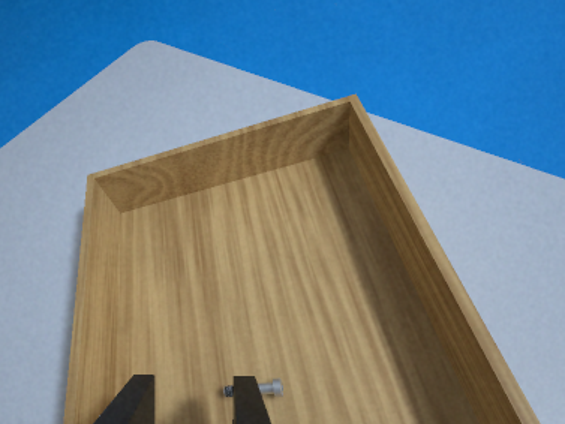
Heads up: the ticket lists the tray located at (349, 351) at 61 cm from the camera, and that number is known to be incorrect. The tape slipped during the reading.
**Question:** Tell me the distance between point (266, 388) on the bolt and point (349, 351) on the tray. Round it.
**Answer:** 4 cm

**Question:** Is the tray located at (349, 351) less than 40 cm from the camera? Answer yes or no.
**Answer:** yes

